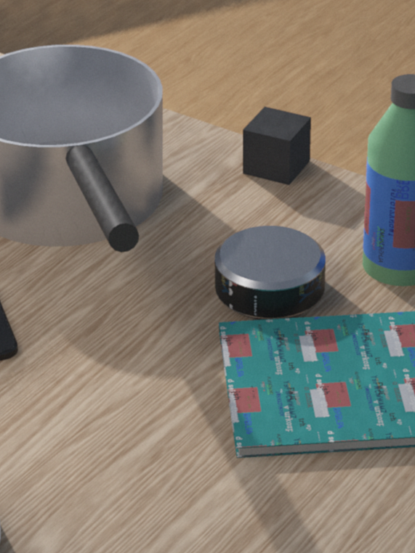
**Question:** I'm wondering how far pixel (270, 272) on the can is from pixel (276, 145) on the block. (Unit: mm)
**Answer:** 184 millimetres

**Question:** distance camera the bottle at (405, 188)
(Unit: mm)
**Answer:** 1299 millimetres

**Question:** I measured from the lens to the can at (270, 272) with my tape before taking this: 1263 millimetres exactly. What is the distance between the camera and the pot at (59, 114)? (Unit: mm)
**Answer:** 1466 millimetres

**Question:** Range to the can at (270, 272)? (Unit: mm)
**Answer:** 1263 millimetres

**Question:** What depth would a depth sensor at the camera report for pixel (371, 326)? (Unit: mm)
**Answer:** 1249 millimetres

